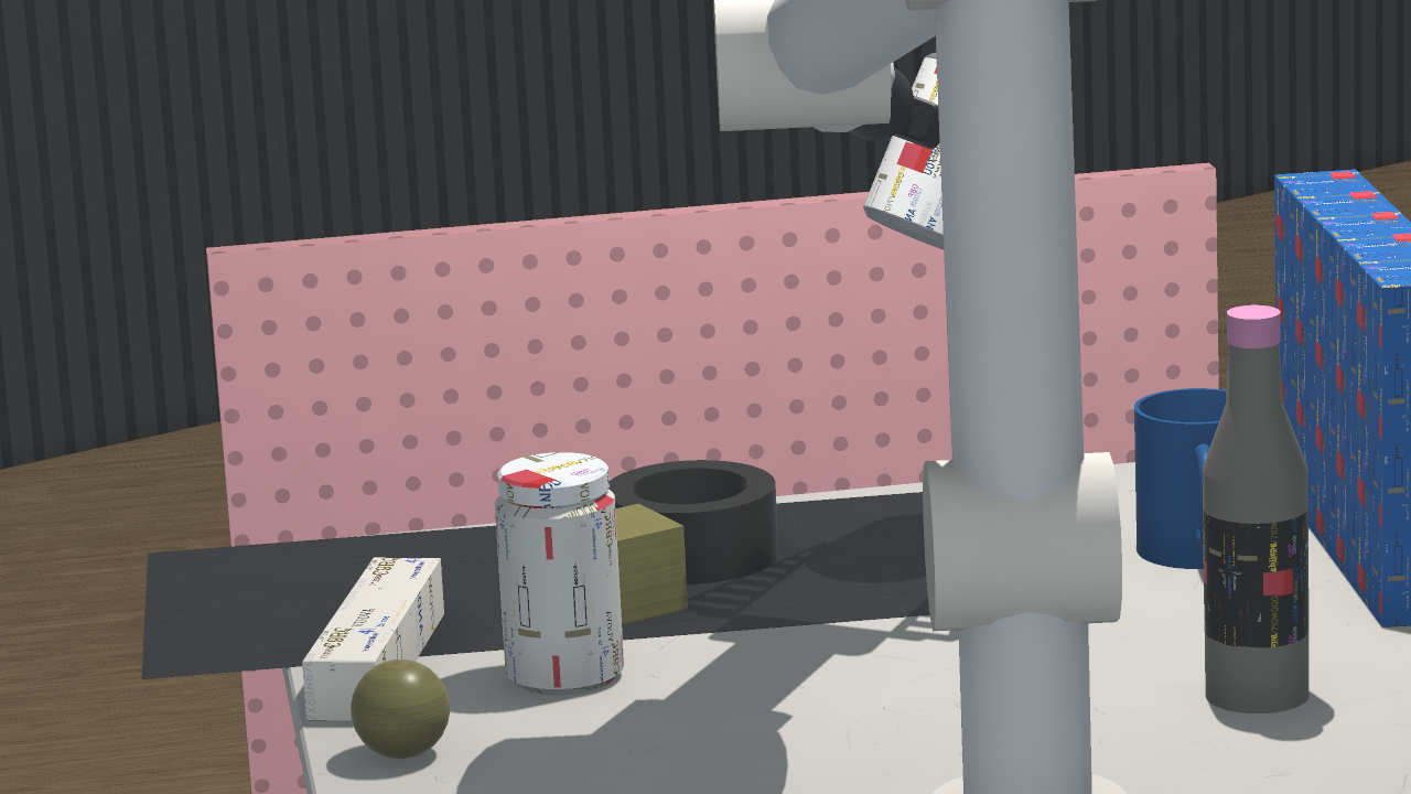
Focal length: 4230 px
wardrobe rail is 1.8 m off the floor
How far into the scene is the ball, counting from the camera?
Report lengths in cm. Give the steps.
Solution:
Actual size ≈ 5.6 cm
Edge pixels: (351, 709), (449, 709)
Apparent size = 449 - 351 = 98 px
Depth = focal length · actual size / apparent size = 4230 · 5.6 / 98 = 241.7 cm
